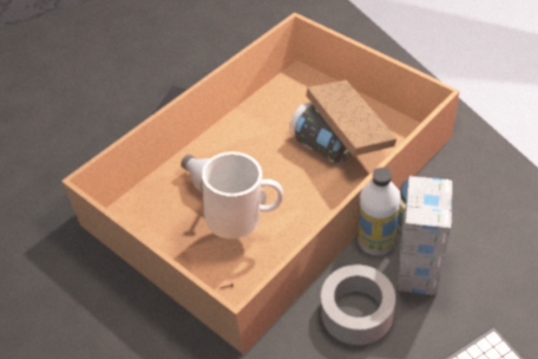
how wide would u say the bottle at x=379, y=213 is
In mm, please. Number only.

60

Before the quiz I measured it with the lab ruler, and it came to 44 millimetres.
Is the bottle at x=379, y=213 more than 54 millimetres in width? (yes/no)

No

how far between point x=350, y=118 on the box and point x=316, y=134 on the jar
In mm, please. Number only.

53

